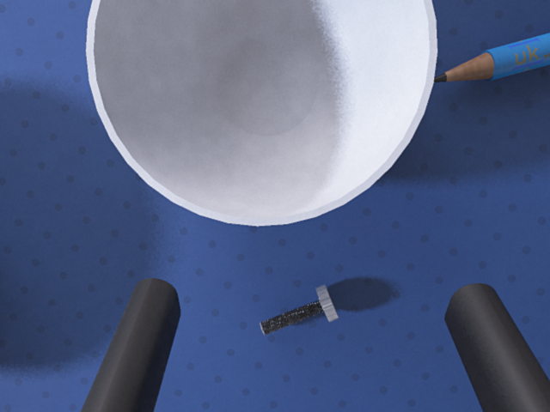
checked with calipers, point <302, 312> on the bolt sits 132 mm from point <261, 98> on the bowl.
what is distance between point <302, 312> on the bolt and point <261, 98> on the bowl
132 mm
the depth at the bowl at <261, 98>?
238 mm
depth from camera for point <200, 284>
252 mm
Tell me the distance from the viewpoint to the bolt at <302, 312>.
237 mm
